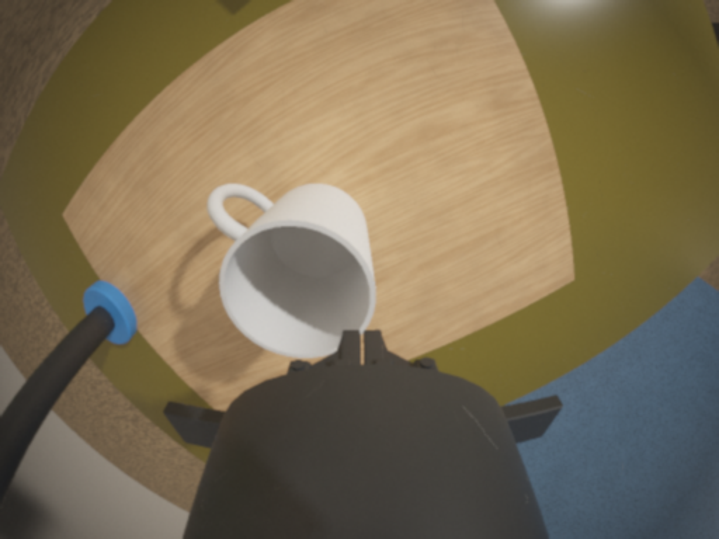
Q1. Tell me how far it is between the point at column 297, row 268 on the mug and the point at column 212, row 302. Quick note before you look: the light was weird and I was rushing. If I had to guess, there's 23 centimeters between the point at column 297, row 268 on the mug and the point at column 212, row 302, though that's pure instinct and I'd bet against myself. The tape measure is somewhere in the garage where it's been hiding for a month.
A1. Roughly 10.9 centimeters.

